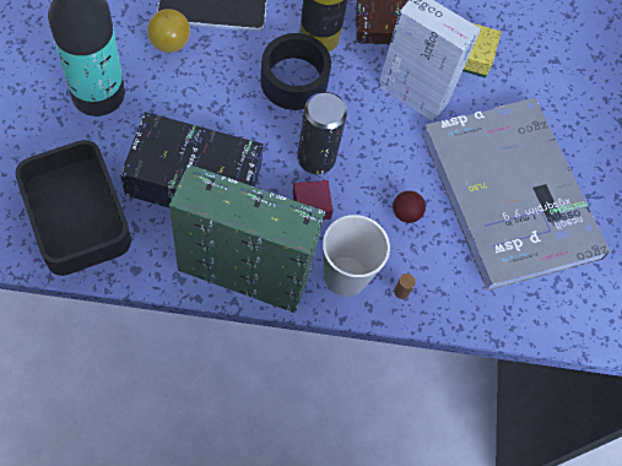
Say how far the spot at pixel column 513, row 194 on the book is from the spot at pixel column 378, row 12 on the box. Approximately 12.9 in
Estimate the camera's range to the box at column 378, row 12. Approximately 51.2 in
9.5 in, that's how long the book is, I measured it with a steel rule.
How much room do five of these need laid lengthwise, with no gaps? 47.5 in
